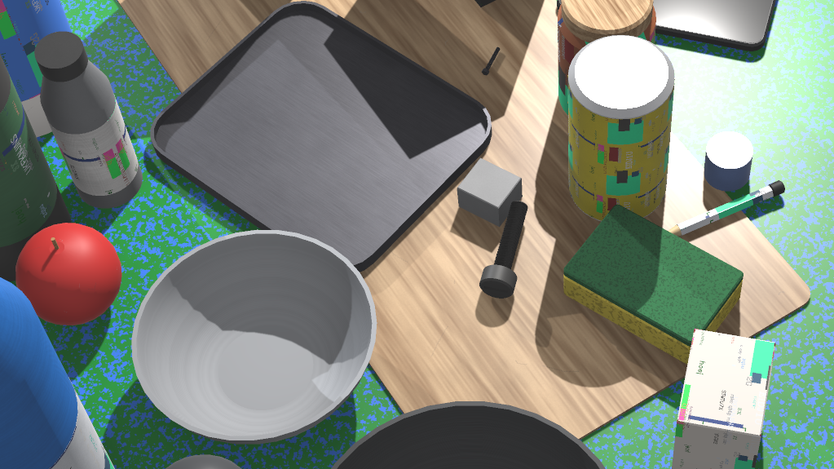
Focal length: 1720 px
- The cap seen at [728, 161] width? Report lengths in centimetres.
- The cap seen at [728, 161]: about 3 cm.
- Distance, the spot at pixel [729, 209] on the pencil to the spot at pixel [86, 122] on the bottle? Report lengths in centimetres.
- It comes to 42 cm.
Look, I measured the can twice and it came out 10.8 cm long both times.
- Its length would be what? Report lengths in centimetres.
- You said it's 10.8 cm.
